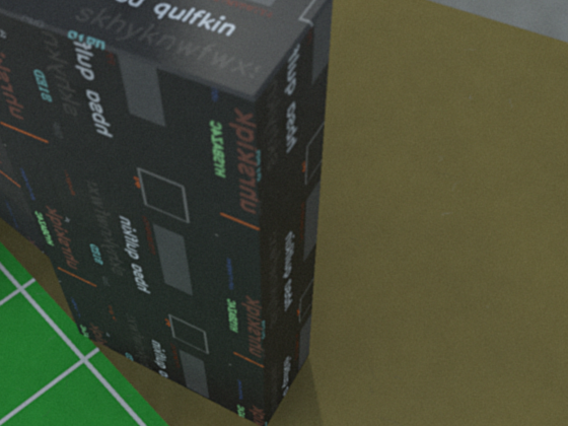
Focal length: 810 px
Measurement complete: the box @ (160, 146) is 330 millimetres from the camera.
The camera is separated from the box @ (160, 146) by 330 millimetres.
